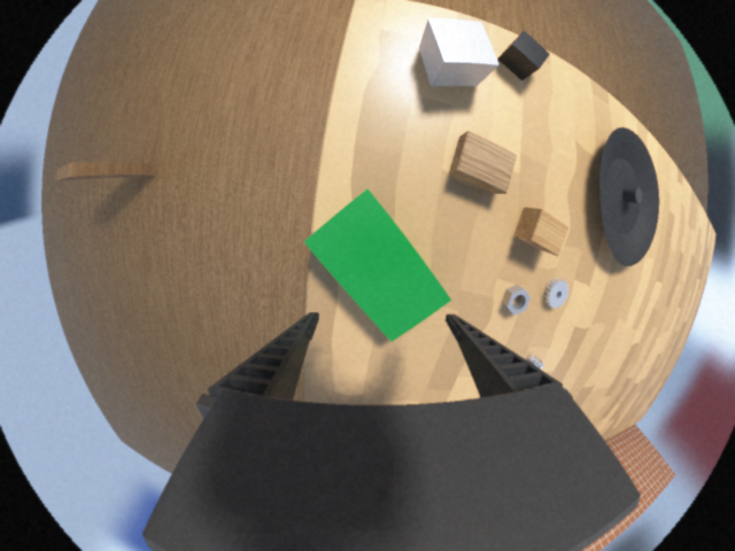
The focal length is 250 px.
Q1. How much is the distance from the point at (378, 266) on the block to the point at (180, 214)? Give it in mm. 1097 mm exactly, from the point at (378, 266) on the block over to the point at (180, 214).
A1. 1097 mm

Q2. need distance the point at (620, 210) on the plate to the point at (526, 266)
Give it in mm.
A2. Around 136 mm

